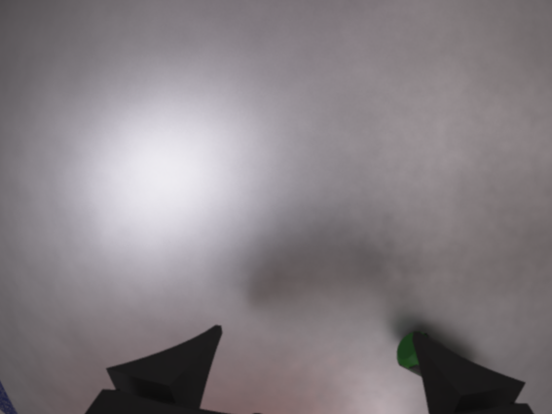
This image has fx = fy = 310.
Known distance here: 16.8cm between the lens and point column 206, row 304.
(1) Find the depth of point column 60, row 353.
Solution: The depth is 21.2cm.
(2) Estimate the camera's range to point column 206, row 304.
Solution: The depth is 16.8cm.
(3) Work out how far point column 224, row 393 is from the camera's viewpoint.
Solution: 19.3cm.
